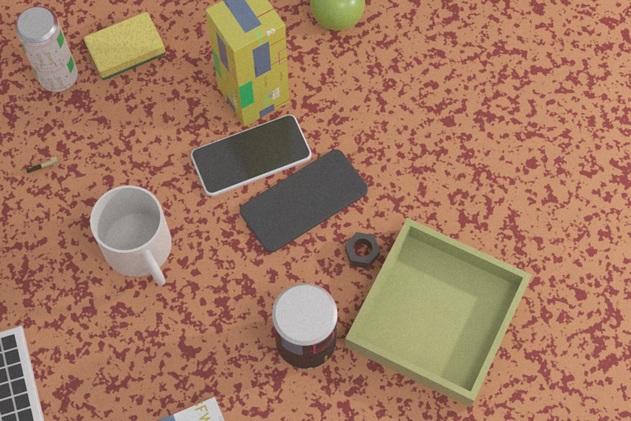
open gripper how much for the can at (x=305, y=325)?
0.07 m
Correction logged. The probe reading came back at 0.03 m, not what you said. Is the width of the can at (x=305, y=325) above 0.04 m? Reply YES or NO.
NO
